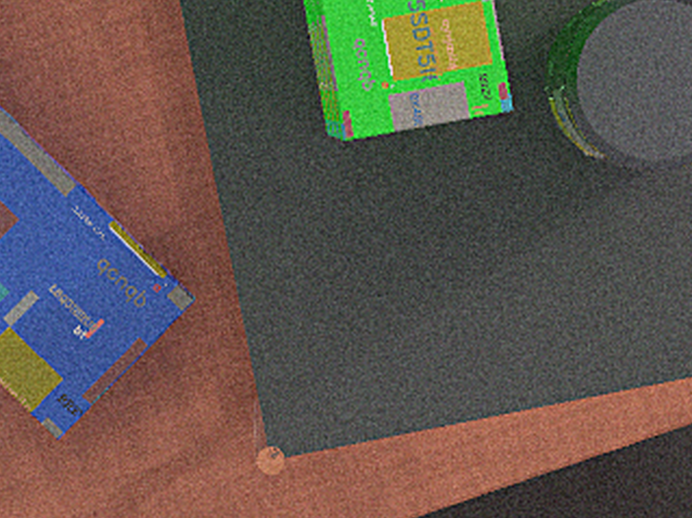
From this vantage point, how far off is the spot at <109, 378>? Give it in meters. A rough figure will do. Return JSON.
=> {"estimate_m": 2.3}
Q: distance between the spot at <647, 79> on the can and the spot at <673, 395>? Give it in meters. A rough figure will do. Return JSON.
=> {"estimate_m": 0.5}
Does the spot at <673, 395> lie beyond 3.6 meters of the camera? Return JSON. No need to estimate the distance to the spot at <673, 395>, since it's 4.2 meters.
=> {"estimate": true}
